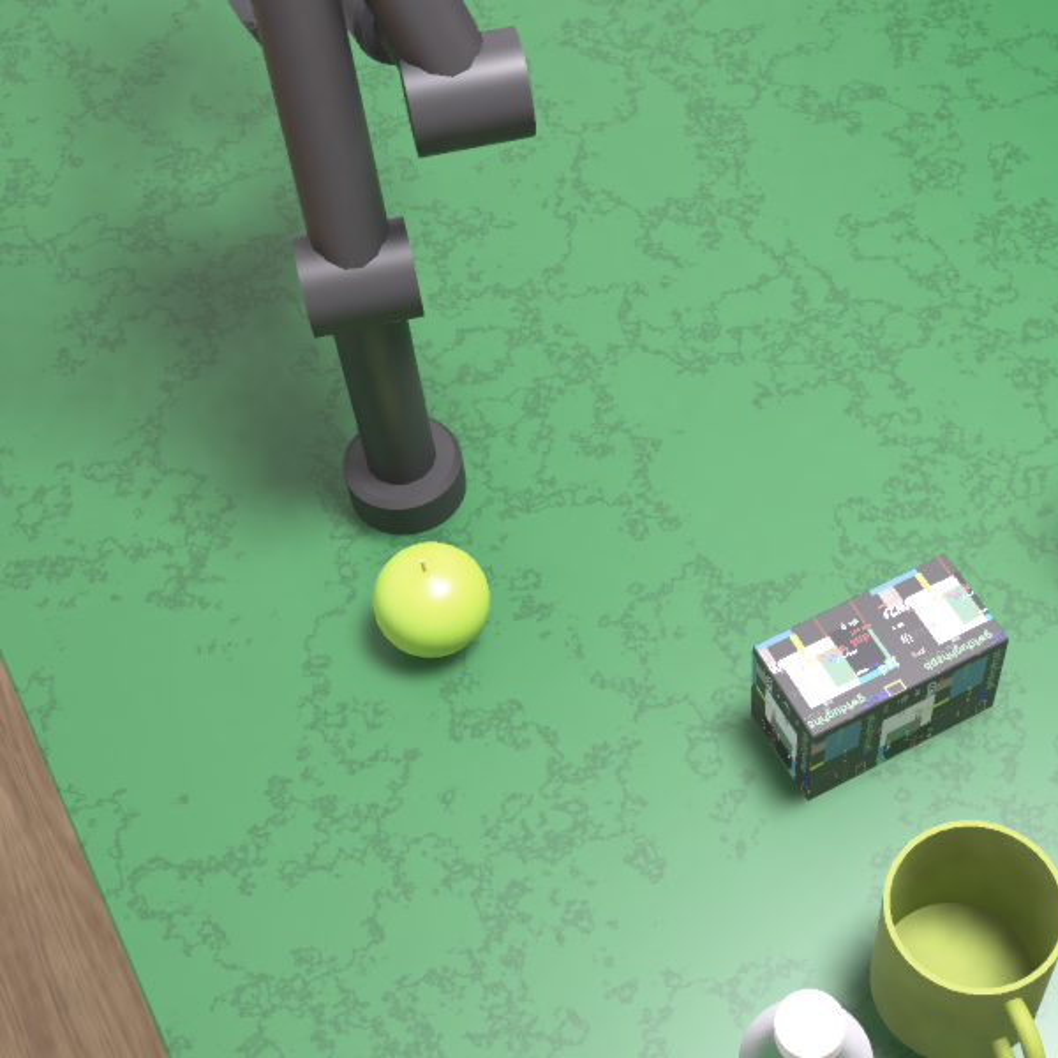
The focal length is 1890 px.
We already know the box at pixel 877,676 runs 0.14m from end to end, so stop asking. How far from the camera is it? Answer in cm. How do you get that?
Actual size = 14.0 cm (your figure)
Edge pixels: (764, 732), (990, 615)
Size in the image = sqrt((990 - 764)^2 + (732 - 615)^2) = 254 px
Distance from the camera = focal length * actual size / size in the image = 1890 * 14.0 / 254 = 104.2 cm
